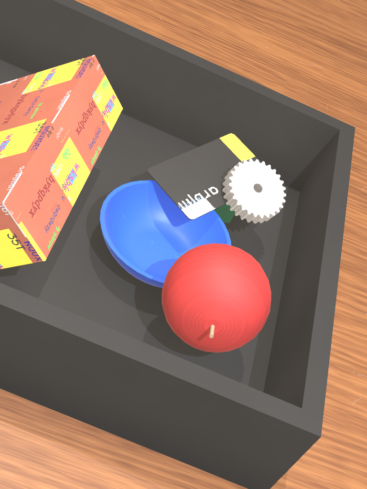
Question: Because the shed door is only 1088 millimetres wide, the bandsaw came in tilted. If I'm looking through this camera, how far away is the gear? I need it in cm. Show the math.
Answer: Physical span ≈ 4.6 cm
Opposite edges: (231, 168), (276, 213)
Span in the image = sqrt((276 - 231)^2 + (213 - 168)^2) = 64 px
Focal length ≈ 790 px
Distance from the camera = focal length * physical span / span in the image = 790 * 4.6 / 64 = 56.8 cm
